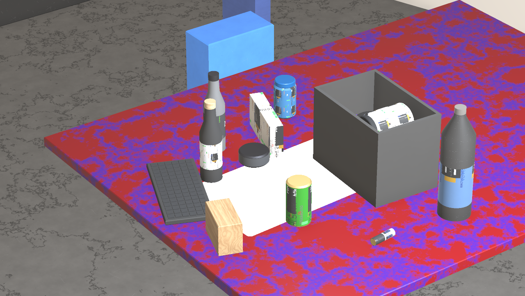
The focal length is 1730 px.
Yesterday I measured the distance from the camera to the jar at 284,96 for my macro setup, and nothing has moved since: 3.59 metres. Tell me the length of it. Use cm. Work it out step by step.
Distance = 359.0 cm, as given
Endpoints: (284, 75), (284, 118)
Size in the image = 118 - 75 = 43 px
Real size = distance · size in the image / focal length = 359.0 · 43 / 1730 = 8.9 cm
